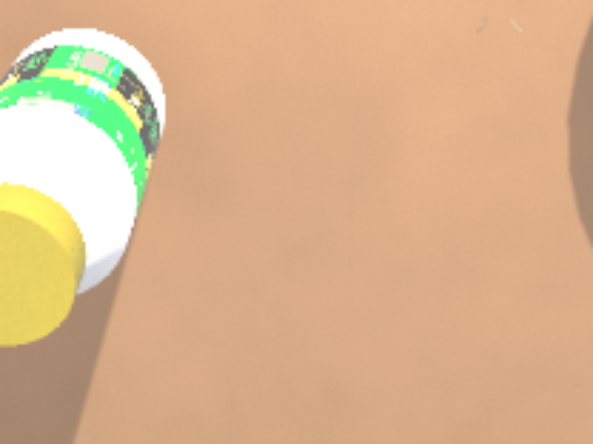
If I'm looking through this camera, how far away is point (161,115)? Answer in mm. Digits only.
318
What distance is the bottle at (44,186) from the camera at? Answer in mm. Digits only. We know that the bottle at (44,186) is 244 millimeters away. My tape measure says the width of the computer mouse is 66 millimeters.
244
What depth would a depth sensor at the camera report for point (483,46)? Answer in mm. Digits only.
319
